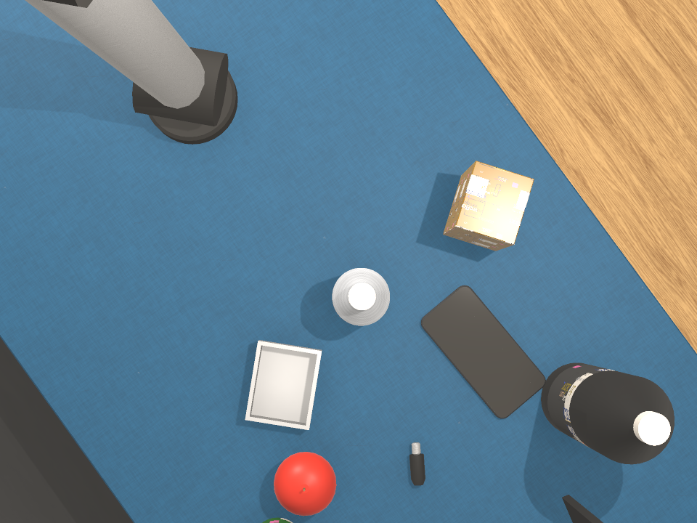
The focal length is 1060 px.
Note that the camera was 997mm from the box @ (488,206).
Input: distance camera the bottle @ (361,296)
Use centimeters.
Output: 99 cm
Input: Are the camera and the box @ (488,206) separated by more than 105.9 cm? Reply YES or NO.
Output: NO
